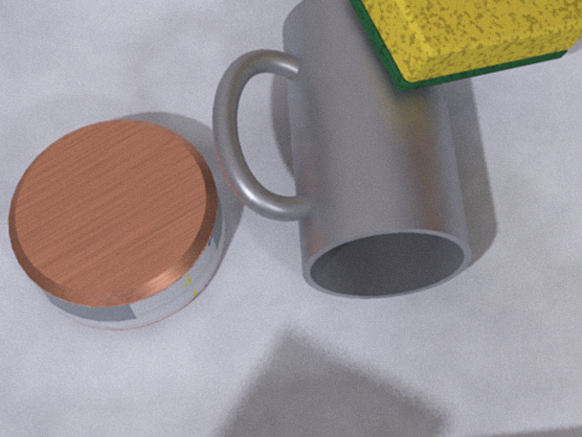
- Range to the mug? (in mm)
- 411 millimeters.
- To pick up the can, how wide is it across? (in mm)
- 82 millimeters.
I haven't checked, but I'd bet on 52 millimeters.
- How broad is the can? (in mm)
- 82 millimeters.
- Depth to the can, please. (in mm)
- 433 millimeters.
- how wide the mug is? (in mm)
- 121 millimeters.
